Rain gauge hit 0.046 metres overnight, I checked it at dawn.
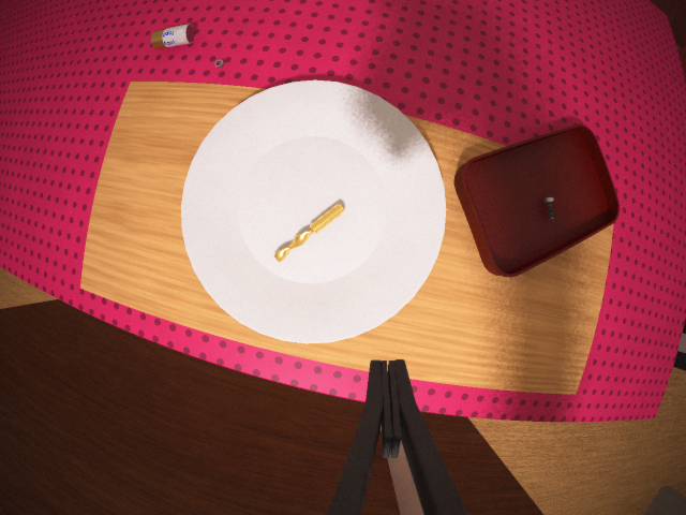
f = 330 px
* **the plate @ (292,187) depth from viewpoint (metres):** 0.311
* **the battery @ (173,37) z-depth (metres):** 0.29
